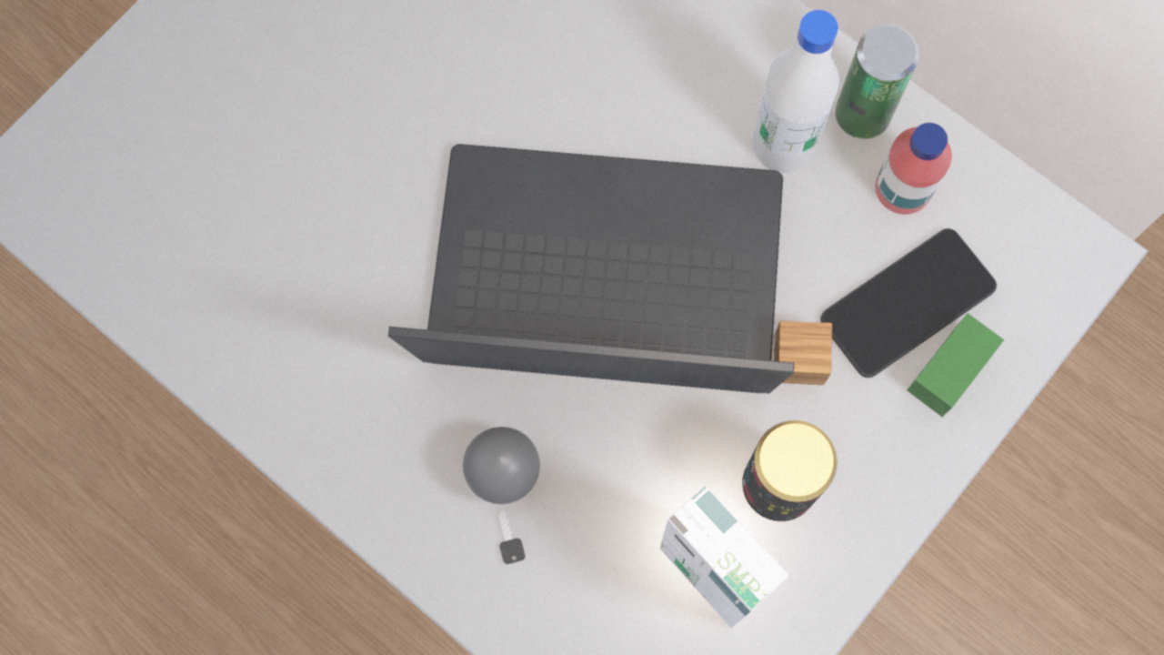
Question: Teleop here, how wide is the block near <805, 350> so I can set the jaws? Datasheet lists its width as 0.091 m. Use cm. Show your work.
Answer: True size = 9.1 cm (your figure)
So the width is 9.1 cm.
